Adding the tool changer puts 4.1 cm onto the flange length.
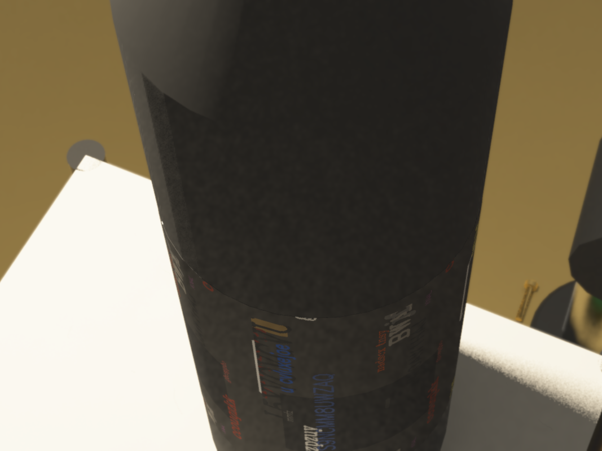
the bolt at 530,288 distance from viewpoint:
95.5 cm
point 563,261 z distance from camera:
97.4 cm
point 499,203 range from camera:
100.3 cm
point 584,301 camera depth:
82.8 cm
